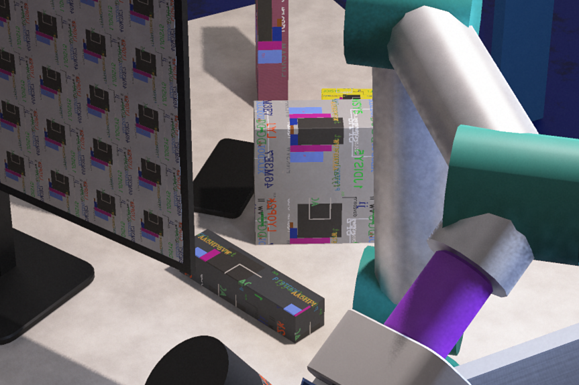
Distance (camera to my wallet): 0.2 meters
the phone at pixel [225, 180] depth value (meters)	2.2
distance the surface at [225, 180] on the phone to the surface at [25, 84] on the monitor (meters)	0.4
